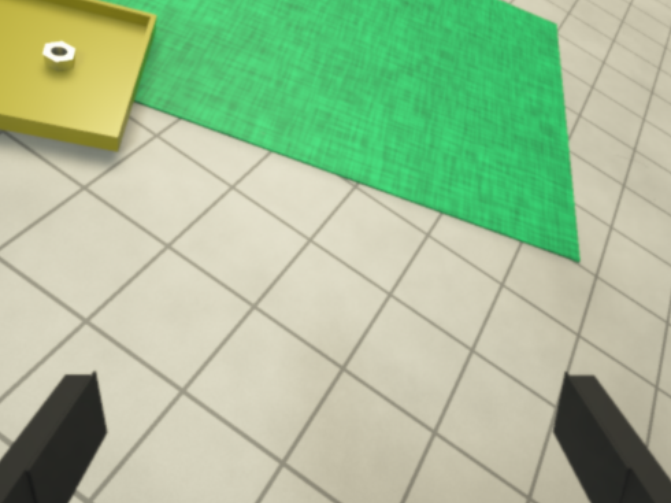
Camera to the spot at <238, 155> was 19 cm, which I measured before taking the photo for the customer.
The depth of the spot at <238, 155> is 19 cm.
